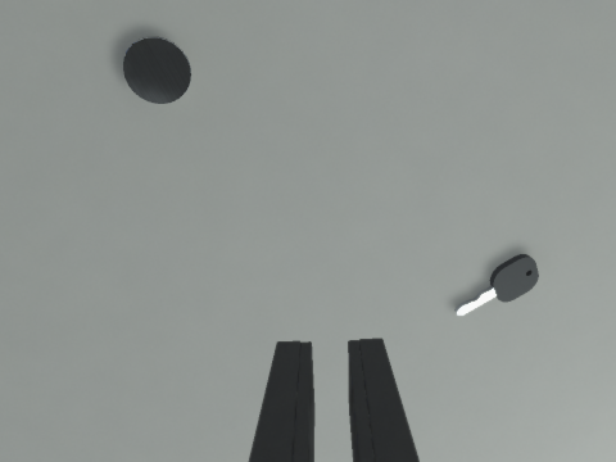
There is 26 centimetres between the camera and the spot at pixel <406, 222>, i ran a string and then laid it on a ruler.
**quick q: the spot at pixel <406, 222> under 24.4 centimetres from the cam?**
No

